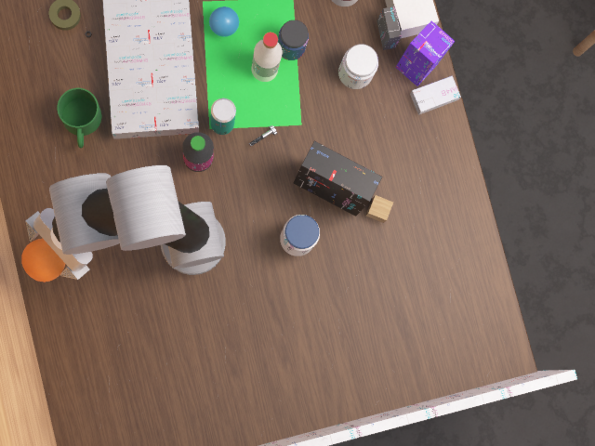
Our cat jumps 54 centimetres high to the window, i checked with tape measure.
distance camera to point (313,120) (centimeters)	262
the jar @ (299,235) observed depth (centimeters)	245
